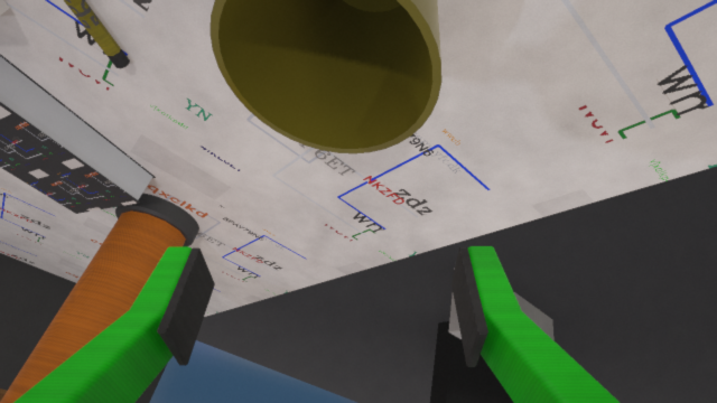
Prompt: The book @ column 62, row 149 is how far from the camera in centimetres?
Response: 34.3

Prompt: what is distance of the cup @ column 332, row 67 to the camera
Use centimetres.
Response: 19.6

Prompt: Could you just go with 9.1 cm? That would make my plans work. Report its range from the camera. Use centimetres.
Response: 19.6

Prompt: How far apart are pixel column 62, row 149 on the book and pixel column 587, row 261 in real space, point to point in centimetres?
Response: 169.9

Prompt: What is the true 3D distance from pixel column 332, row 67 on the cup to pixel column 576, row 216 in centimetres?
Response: 139.8

